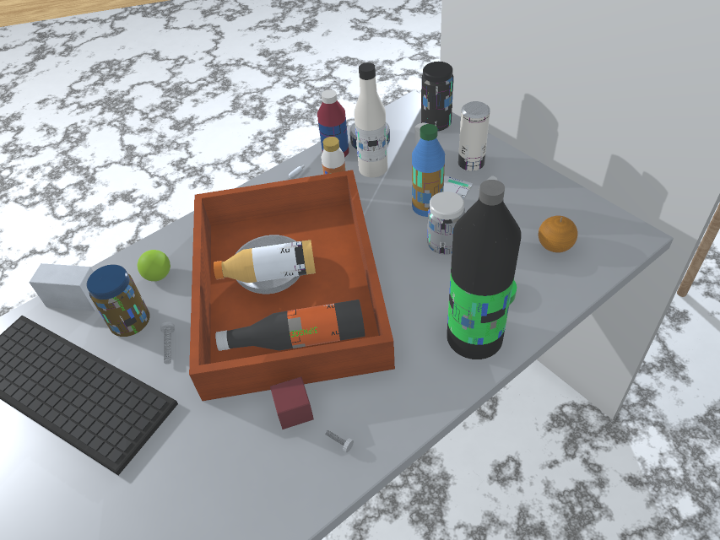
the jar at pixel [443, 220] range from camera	42 inches
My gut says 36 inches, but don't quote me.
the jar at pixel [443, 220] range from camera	42 inches
